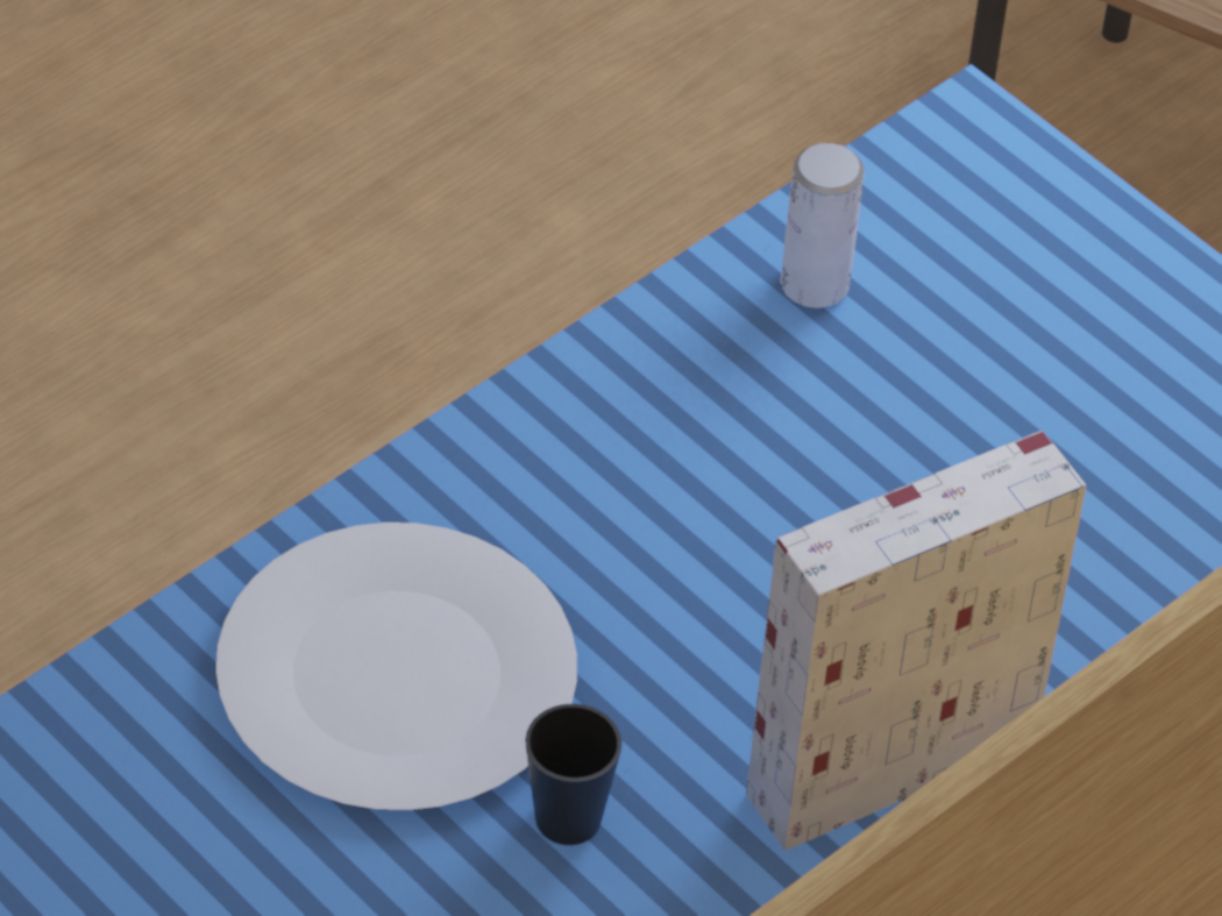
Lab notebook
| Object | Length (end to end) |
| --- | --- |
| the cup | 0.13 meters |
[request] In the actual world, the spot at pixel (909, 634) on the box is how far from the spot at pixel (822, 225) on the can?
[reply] 0.63 meters.
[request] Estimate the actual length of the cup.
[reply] 0.13 meters.
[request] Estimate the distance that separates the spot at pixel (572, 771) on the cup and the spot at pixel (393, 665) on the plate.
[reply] 0.22 meters.
